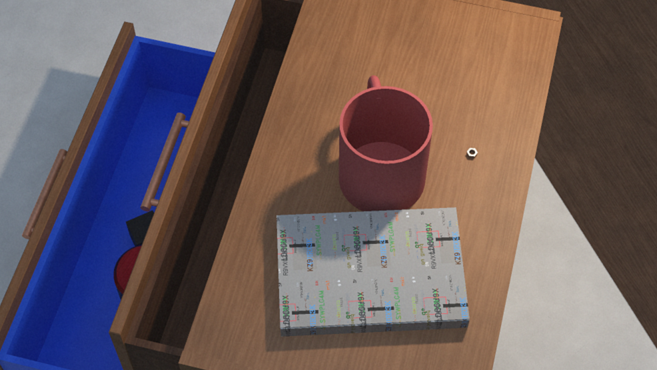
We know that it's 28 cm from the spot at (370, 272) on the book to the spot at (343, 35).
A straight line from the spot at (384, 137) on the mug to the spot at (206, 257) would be 23 cm long.
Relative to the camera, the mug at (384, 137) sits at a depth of 113 cm.
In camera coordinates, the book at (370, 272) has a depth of 105 cm.
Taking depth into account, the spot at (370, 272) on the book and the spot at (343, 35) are 28 cm apart.
